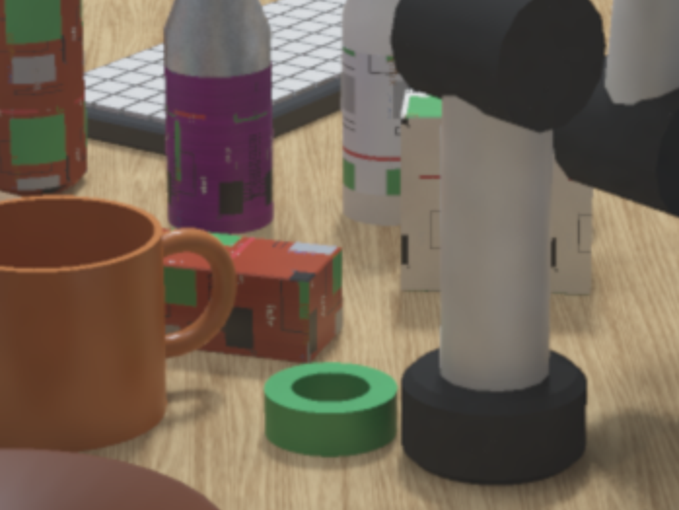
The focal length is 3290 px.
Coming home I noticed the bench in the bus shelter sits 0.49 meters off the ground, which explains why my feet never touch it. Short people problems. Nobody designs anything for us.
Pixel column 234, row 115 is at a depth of 1.49 meters.
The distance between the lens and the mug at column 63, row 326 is 1.29 meters.
